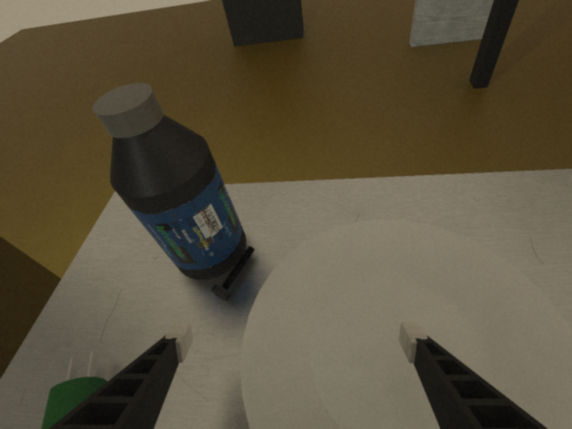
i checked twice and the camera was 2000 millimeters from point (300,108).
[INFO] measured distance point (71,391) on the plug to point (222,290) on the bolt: 95 millimeters
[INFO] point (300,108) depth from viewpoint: 2000 millimeters
